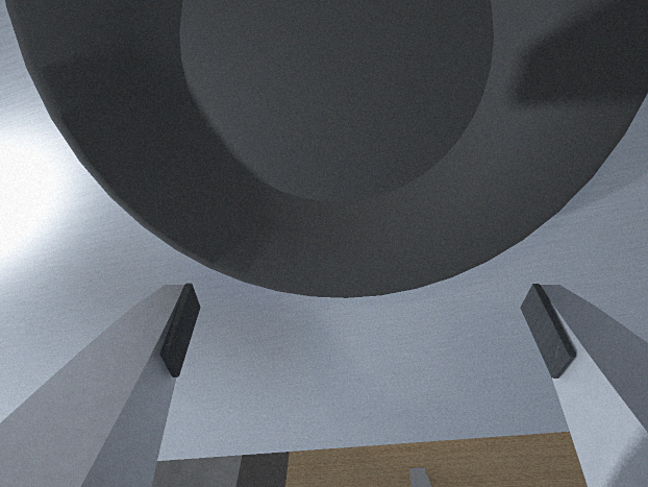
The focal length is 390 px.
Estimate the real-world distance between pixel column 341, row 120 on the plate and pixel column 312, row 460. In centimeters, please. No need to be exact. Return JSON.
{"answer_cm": 247}
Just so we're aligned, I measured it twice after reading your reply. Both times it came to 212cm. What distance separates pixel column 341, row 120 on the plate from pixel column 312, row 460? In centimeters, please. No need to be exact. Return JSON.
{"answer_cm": 212}
